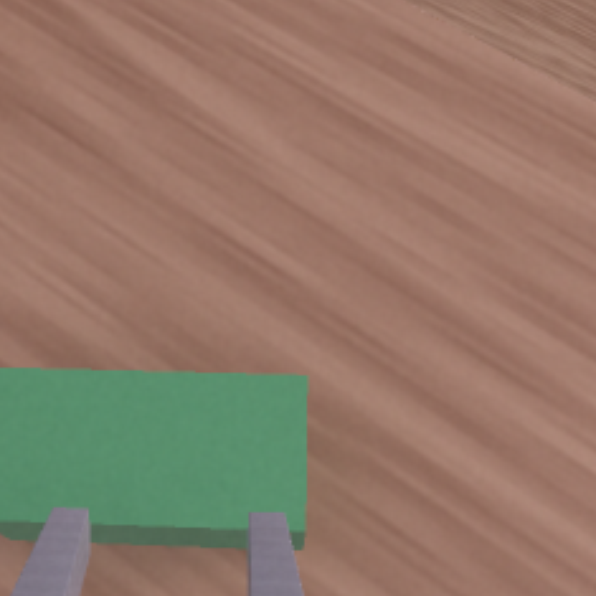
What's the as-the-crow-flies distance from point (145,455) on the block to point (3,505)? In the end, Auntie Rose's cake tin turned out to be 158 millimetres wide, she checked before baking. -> about 31 millimetres
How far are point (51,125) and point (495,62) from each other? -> about 126 millimetres
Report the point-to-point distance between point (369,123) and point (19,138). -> about 97 millimetres
